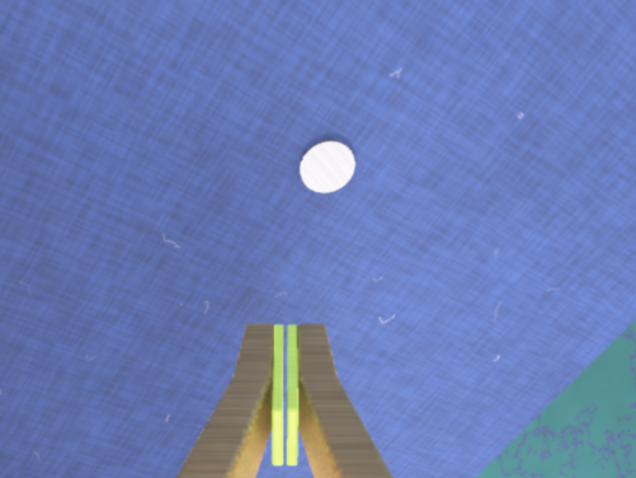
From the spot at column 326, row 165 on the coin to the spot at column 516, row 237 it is 9.3cm.
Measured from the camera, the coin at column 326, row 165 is 24cm away.
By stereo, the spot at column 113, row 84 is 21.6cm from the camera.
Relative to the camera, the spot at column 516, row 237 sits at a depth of 29.2cm.
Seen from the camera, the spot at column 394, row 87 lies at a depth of 24.1cm.
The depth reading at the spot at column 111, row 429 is 29.6cm.
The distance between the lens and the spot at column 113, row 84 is 21.6cm.
